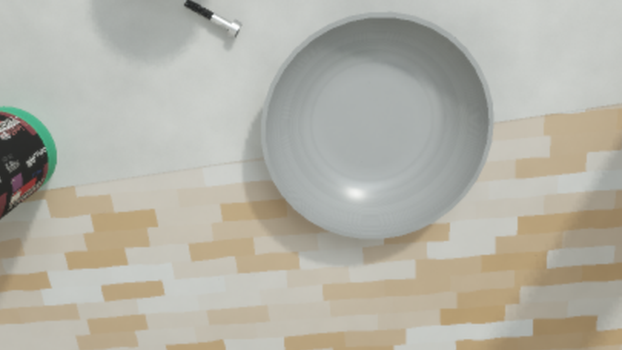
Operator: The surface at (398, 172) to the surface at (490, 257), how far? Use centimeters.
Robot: Roughly 9.7 cm in a straight line.
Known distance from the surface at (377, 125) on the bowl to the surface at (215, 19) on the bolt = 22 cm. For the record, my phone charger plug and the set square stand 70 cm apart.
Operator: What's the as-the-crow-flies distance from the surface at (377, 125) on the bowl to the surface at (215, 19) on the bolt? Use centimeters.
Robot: I get 22 cm.
